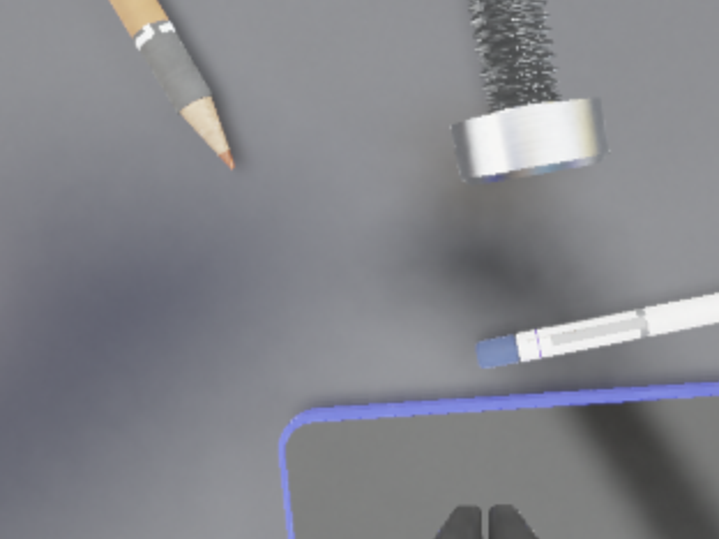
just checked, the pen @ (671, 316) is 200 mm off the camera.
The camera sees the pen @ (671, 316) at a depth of 200 mm.
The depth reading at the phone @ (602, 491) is 207 mm.
